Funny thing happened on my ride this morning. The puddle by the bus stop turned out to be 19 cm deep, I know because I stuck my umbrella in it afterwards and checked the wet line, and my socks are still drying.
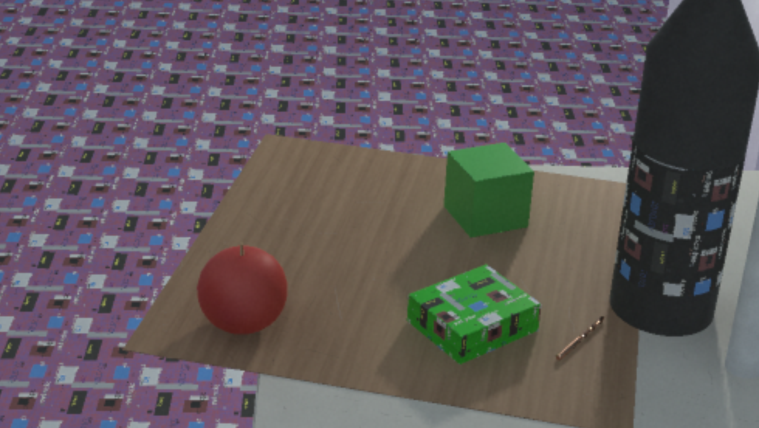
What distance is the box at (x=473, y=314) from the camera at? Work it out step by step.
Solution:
Real size ≈ 9.0 cm
Edge pixels: (423, 334), (523, 291)
Apparent size = √((523 − 423)² + (334 − 291)²) = 109 px
Focal length ≈ 1260 px
Depth = focal length × real size / apparent size = 1260 × 9.0 / 109 = 104.0 cm
